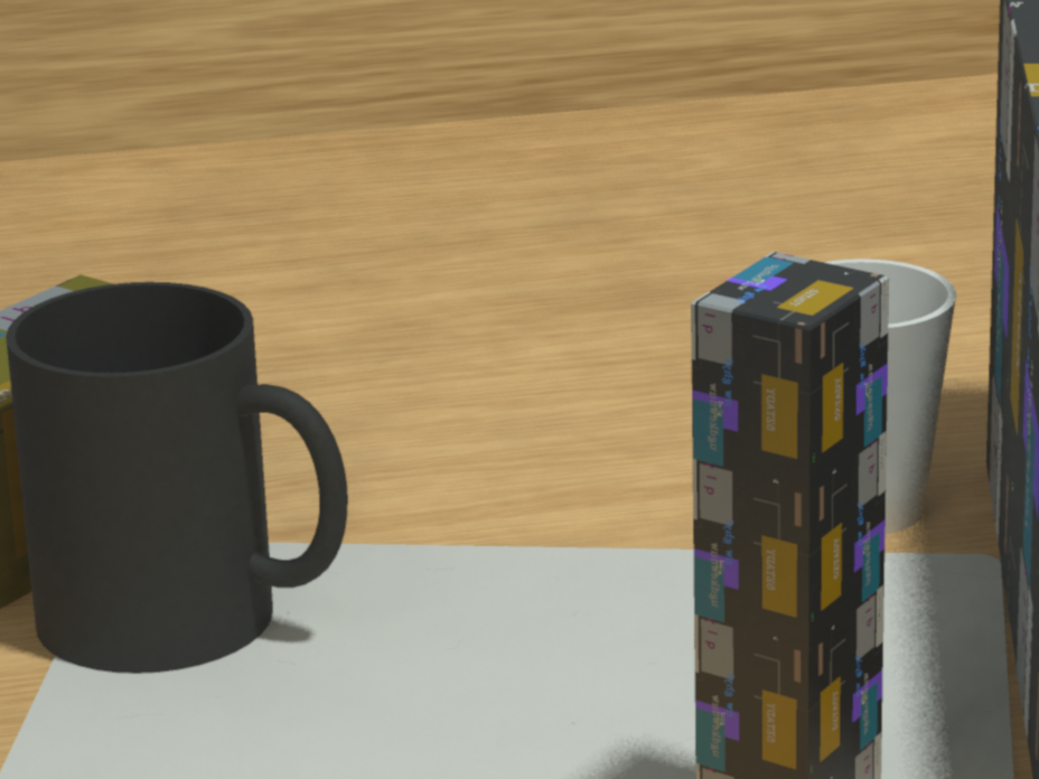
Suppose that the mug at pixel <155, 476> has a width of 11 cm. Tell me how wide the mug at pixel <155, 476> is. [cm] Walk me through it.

Real size ≈ 11.0 cm, as given
So the width is 11.0 cm.
